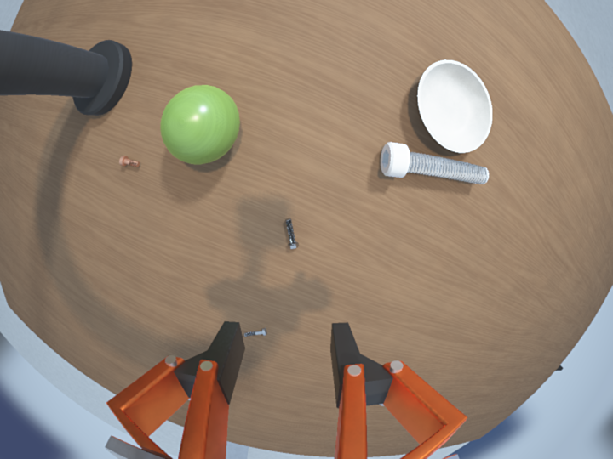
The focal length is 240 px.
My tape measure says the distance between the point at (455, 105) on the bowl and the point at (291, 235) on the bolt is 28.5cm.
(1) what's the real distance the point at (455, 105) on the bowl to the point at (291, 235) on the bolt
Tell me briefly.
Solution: 28.5cm, as you mentioned.
